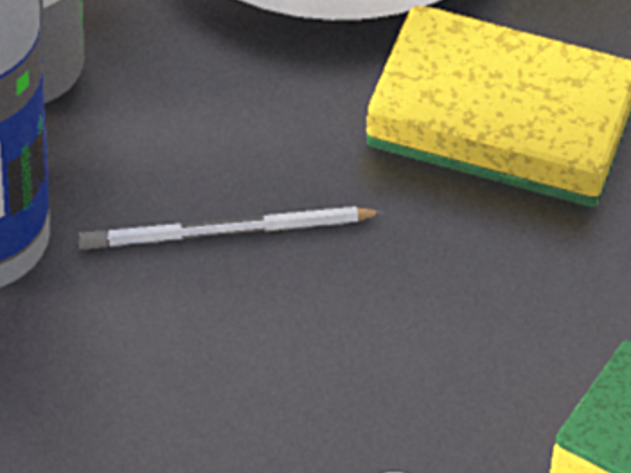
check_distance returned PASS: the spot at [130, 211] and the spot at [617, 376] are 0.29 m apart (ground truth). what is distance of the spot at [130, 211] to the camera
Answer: around 1.67 m
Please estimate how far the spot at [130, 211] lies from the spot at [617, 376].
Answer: 0.29 m
